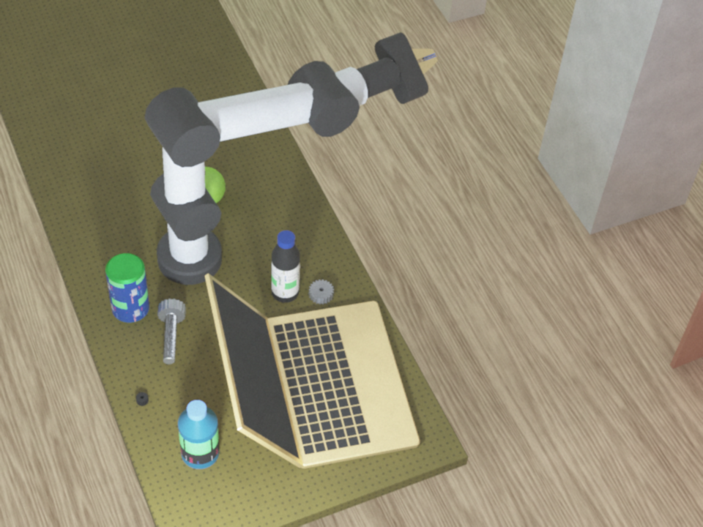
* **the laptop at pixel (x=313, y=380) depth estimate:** 7 feet
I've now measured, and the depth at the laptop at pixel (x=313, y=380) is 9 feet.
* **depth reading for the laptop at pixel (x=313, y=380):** 9 feet
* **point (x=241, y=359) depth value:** 9 feet
